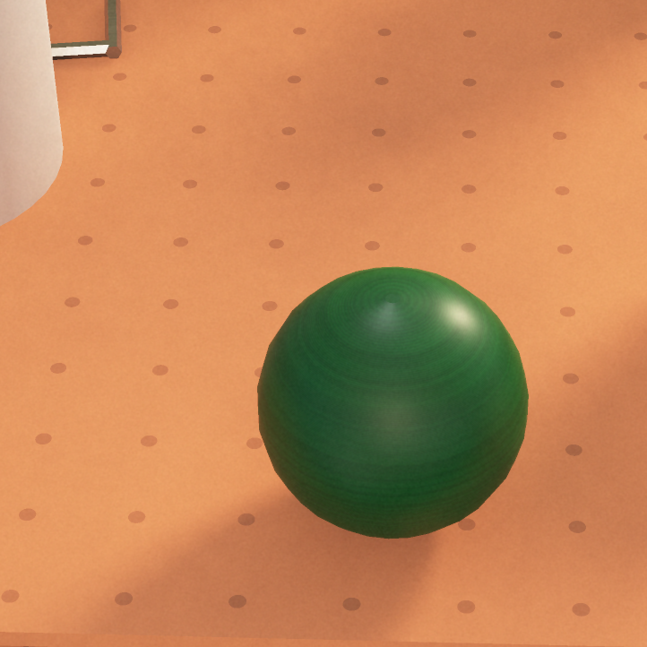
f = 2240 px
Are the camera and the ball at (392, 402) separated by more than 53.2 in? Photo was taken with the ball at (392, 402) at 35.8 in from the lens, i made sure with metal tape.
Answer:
Nope
